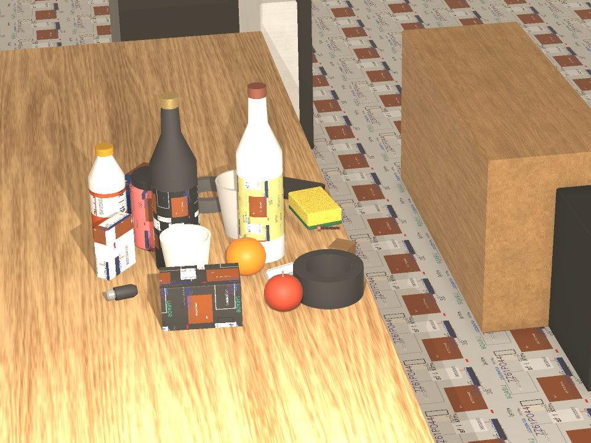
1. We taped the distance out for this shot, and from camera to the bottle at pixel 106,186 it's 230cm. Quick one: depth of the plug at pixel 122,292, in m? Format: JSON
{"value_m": 2.21}
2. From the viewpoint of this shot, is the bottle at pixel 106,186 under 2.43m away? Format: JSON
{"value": true}
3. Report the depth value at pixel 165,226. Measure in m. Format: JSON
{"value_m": 2.25}
